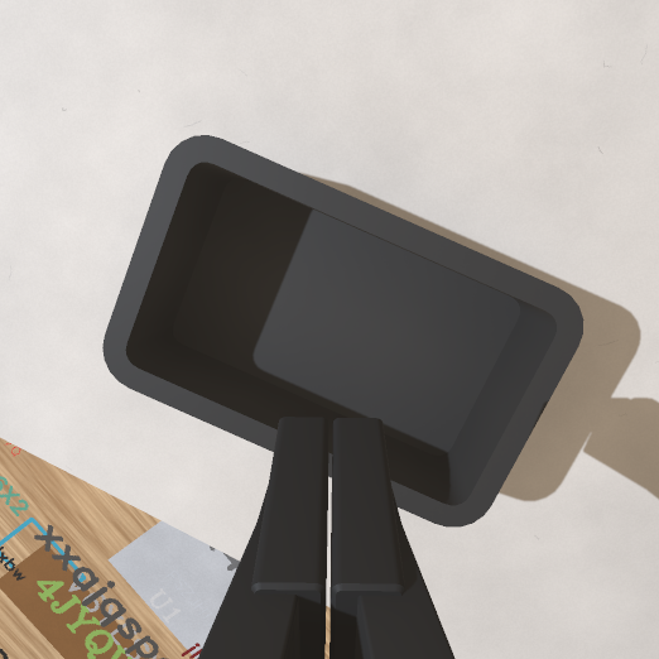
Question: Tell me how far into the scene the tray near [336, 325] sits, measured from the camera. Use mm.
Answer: 189 millimetres

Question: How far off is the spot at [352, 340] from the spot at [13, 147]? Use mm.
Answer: 148 millimetres

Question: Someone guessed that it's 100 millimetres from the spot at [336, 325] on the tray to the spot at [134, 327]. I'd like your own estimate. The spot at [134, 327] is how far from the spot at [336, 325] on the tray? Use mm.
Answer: 71 millimetres

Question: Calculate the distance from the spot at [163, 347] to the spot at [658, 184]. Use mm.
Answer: 185 millimetres

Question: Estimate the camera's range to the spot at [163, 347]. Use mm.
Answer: 182 millimetres

